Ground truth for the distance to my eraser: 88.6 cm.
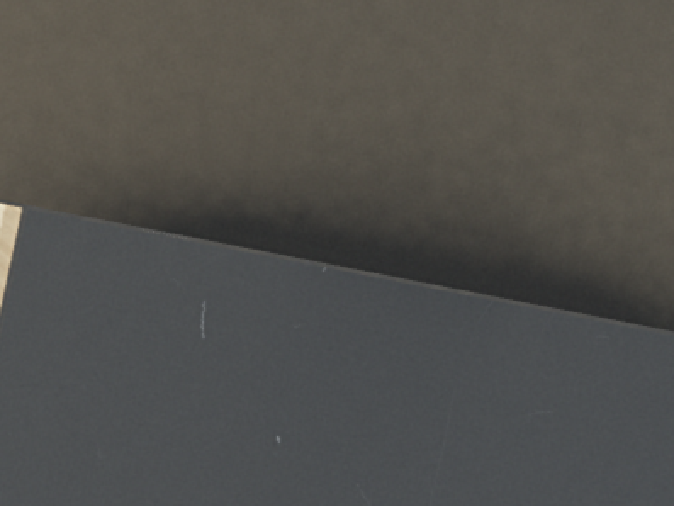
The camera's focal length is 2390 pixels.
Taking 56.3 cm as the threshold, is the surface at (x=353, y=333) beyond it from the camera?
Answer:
yes
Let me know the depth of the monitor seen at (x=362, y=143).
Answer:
approx. 43 cm
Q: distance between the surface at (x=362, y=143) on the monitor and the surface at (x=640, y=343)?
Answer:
approx. 25.2 cm
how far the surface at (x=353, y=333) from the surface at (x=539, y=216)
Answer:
approx. 20 cm
